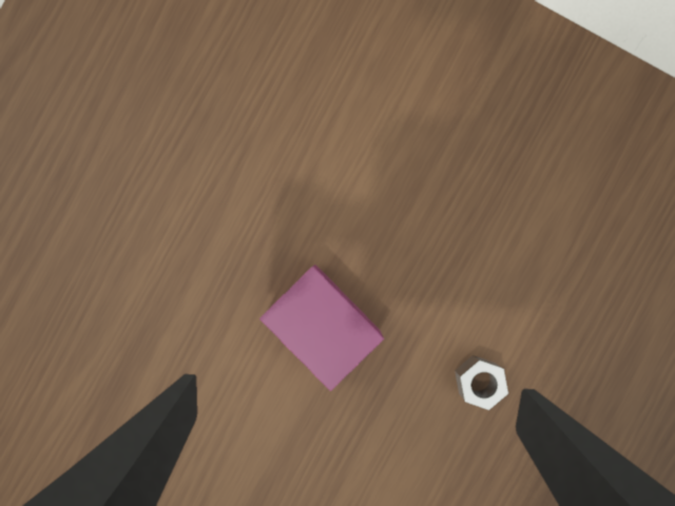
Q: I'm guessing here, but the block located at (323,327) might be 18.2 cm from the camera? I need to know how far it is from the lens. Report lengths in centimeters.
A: approx. 14.9 cm
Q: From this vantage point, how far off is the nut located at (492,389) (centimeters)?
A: approx. 16 cm
